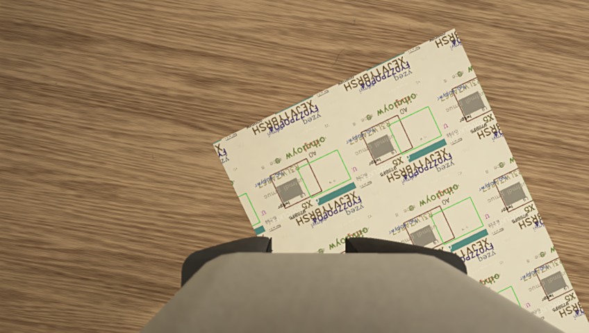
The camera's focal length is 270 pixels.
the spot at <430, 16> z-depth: 209 mm
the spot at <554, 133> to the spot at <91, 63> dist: 368 mm
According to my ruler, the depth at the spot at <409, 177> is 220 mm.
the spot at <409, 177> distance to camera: 220 mm
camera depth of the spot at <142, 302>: 219 mm
